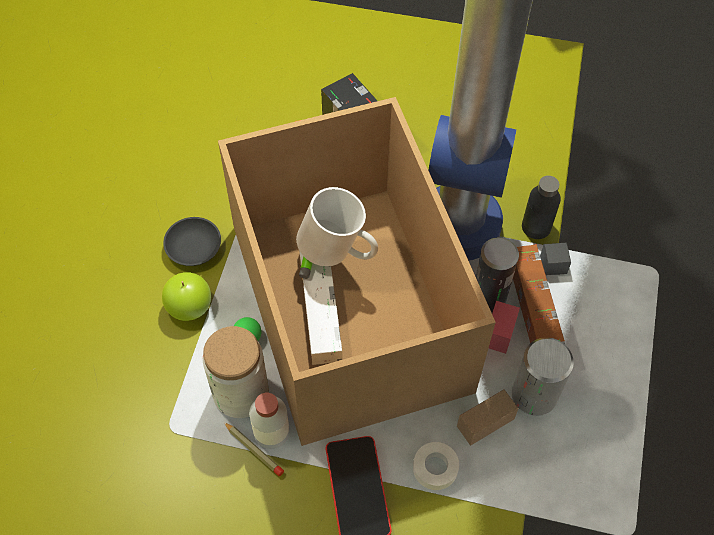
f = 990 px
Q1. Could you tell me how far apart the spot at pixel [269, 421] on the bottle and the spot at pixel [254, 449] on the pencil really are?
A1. 8cm.

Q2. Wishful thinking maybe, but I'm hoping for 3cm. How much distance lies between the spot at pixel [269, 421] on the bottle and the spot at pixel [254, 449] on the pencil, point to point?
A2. 8cm.

